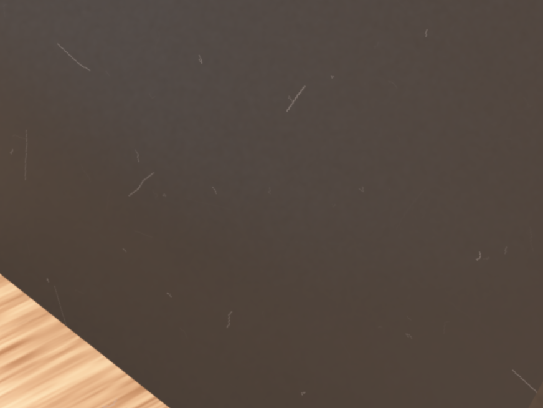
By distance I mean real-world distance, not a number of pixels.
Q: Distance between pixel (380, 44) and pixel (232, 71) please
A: 5.1 cm
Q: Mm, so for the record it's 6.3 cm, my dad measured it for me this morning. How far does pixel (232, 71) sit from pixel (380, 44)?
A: 6.3 cm
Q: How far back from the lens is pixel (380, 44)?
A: 46.5 cm
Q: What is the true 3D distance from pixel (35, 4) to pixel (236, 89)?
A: 8.8 cm
